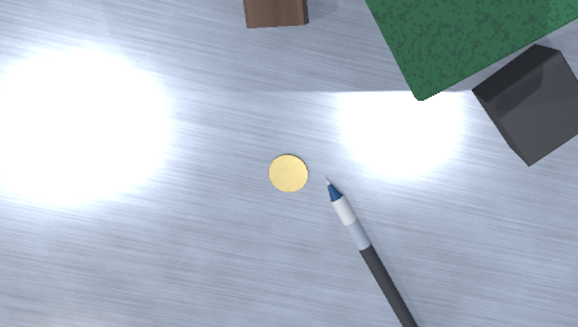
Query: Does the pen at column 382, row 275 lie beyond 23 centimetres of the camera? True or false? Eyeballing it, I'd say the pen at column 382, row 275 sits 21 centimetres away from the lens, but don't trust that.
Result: True.
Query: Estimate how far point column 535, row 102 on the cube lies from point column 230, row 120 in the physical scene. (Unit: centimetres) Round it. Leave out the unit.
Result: 15
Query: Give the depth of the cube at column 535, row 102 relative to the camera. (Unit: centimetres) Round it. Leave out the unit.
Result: 22
